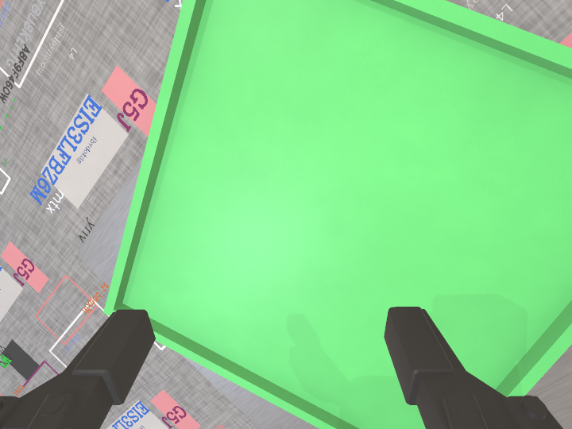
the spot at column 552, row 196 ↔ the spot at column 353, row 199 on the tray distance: 11 centimeters
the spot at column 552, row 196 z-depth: 16 centimeters
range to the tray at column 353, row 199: 19 centimeters
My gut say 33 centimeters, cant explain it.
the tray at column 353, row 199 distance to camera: 19 centimeters
